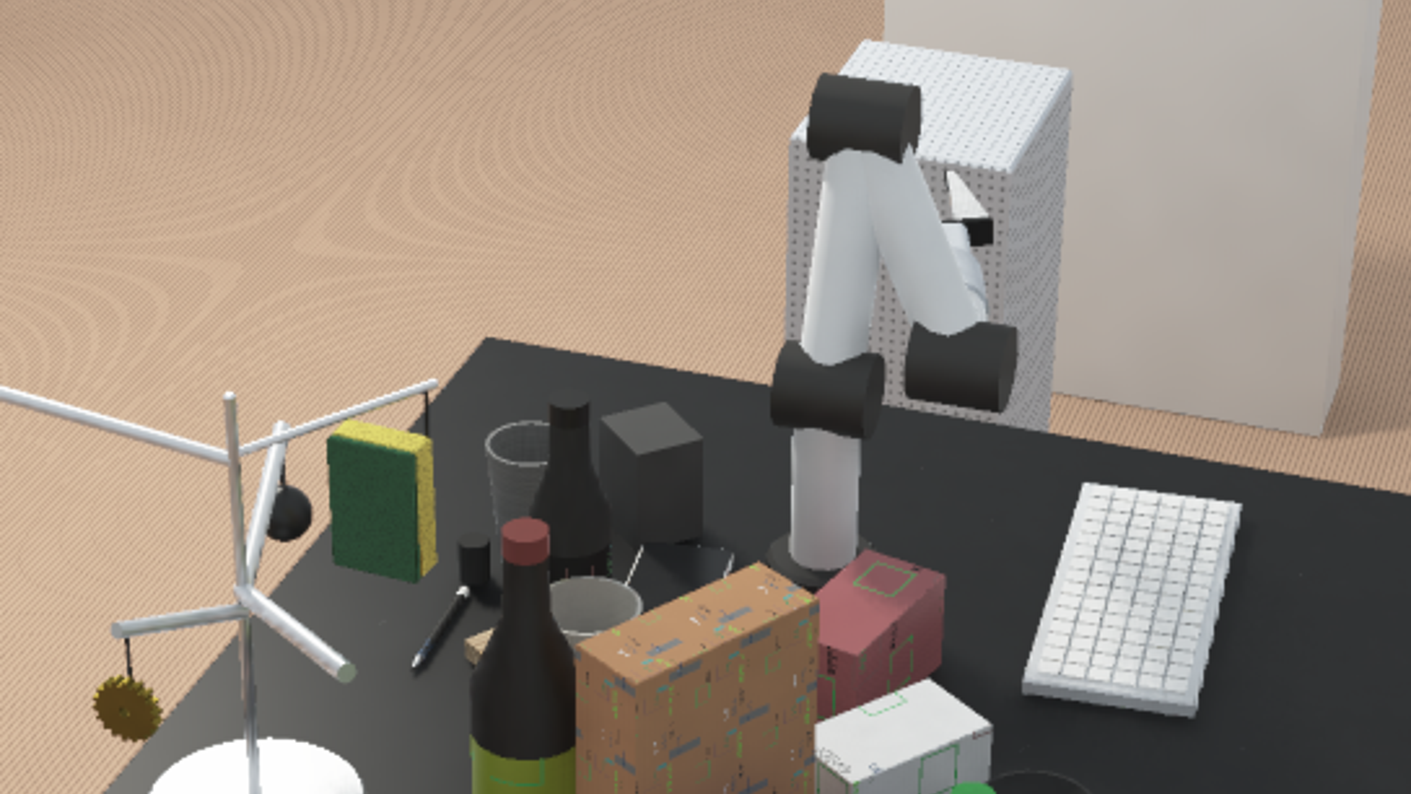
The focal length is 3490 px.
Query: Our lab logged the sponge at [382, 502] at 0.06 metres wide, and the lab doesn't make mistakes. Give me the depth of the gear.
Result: approx. 1.95 metres
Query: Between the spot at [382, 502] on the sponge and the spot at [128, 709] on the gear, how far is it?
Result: approx. 0.18 metres
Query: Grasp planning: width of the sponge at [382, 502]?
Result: 0.06 metres
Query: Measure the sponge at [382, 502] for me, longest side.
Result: approx. 0.09 metres
